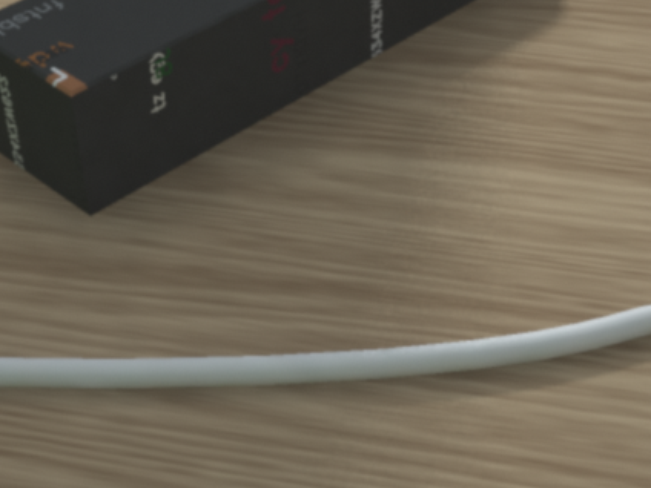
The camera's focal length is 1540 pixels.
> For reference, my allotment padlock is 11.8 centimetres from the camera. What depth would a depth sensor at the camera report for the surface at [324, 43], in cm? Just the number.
41
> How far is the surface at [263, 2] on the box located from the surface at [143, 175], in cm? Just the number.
5.3
